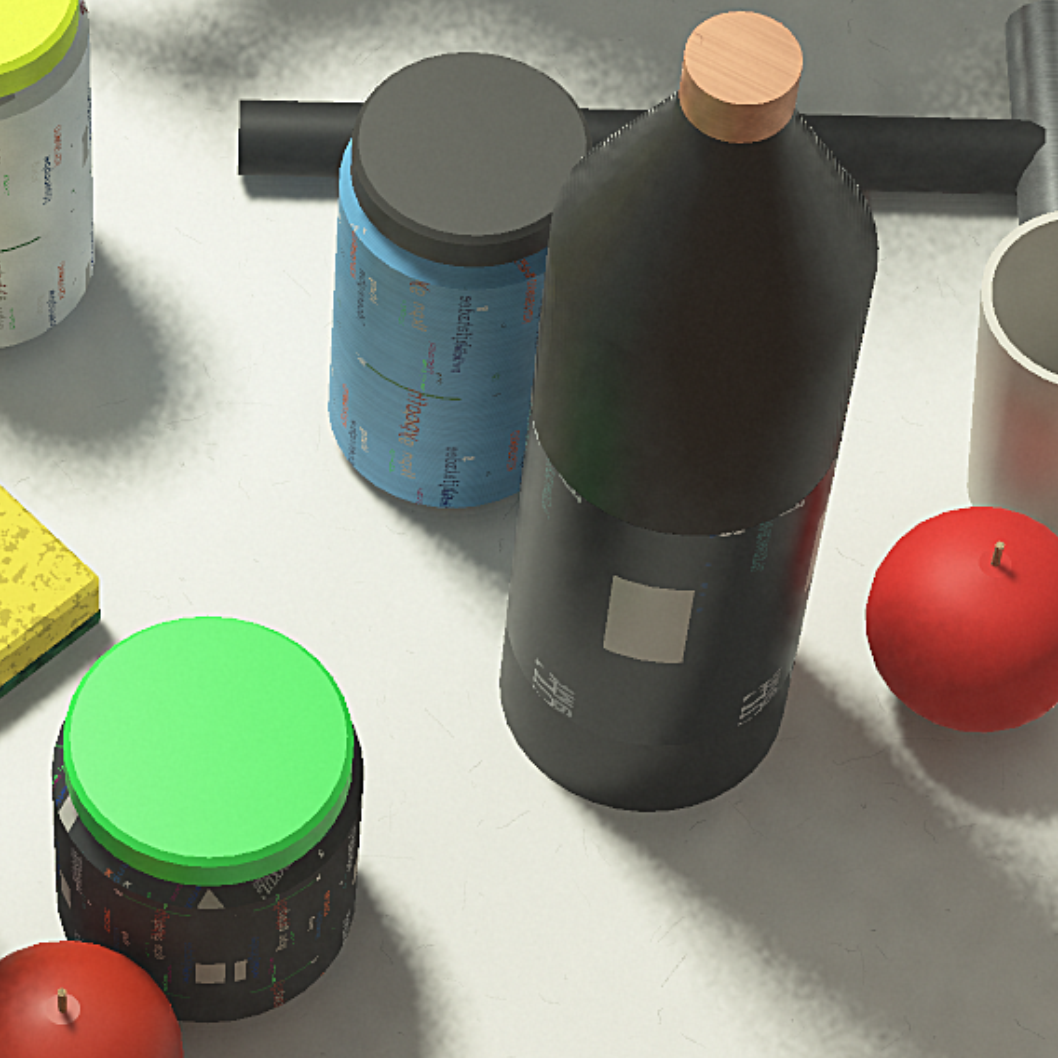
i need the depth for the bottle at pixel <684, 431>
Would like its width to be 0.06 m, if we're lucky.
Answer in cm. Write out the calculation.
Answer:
Actual span ≈ 8.6 cm
Endpoints: (531, 392), (843, 429)
Apparent span = √((843 − 531)² + (429 − 392)²) = 314 px
Focal length ≈ 4920 px
Depth = focal length × actual span ÷ apparent span = 4920 × 8.6 ÷ 314 = 134.8 cm
